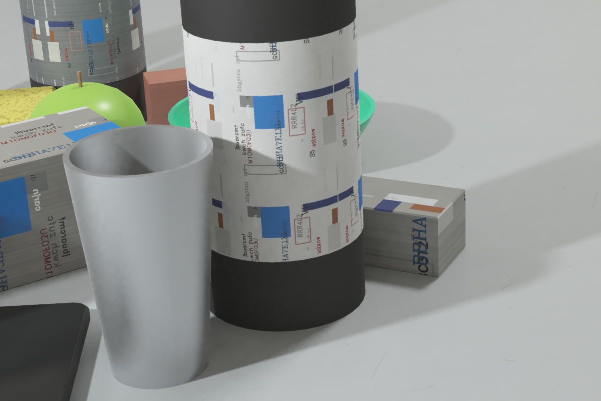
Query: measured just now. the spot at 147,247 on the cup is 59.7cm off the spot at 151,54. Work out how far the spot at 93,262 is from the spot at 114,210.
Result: Around 3.7cm
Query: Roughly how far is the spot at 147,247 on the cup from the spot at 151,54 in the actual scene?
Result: 59.7cm
